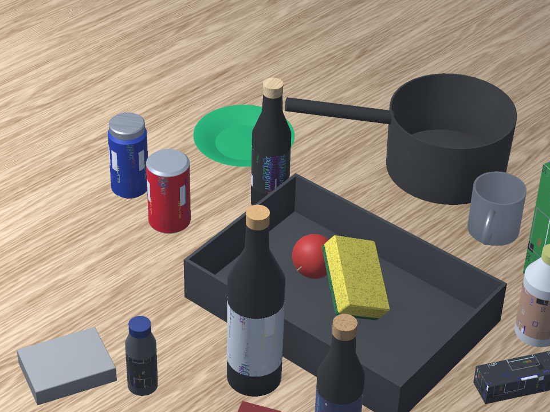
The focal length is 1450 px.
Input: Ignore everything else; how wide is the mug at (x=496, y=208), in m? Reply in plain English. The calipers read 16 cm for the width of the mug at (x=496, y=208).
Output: 0.16 m
